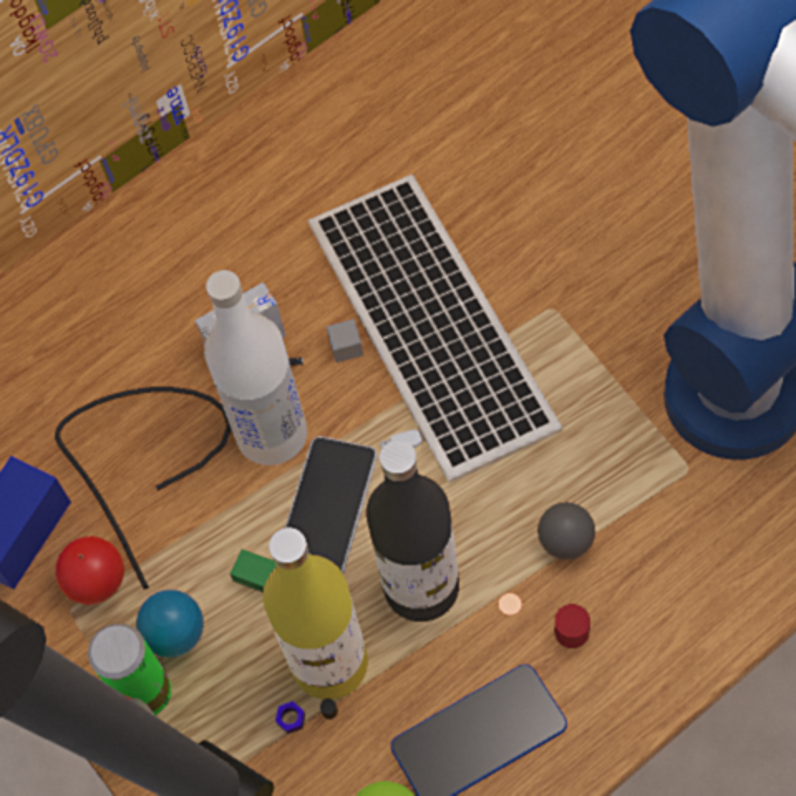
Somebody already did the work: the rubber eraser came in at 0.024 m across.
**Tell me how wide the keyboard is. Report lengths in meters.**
0.13 m.

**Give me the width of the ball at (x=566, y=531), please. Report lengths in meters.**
0.05 m.

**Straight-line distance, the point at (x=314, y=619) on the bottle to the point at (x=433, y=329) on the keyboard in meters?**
0.44 m.

